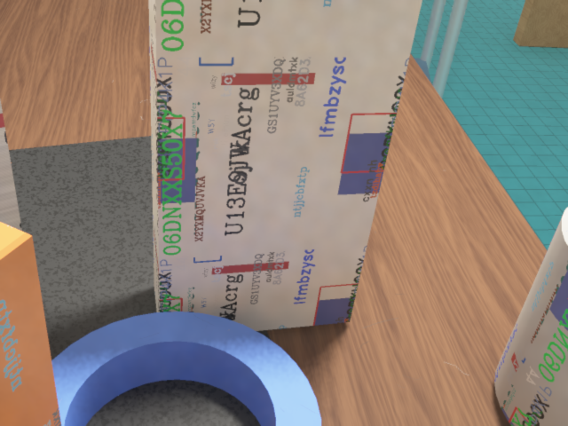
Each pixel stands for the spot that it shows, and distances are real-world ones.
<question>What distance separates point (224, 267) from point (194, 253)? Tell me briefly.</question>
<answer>About 1.6 centimetres.</answer>
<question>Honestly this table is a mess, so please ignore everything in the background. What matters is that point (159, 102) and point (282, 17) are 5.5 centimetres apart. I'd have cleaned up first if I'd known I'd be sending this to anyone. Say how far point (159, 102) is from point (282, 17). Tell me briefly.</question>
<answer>5.5 centimetres</answer>
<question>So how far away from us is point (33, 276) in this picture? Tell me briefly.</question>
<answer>It's 13 centimetres away.</answer>
